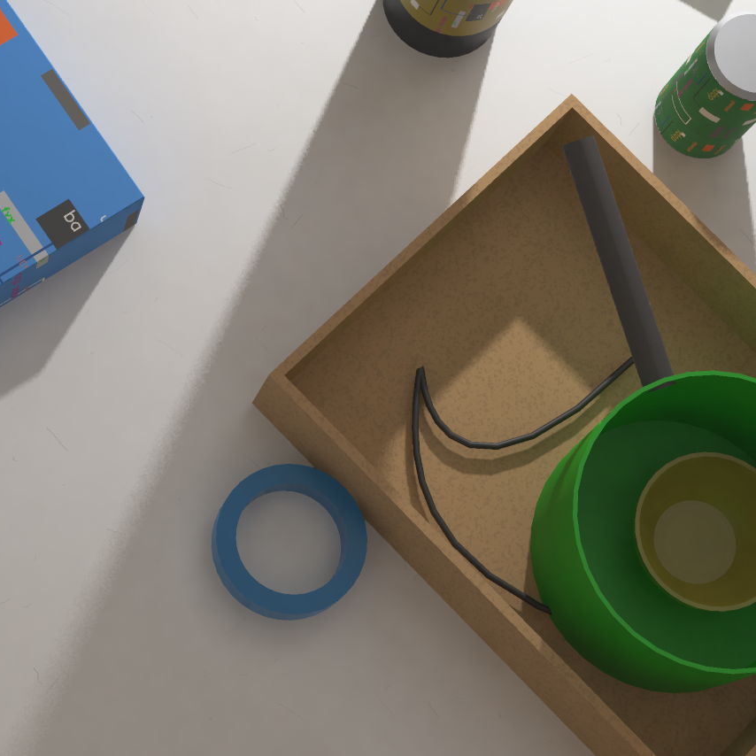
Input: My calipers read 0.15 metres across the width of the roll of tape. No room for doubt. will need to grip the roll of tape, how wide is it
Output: 0.15 metres
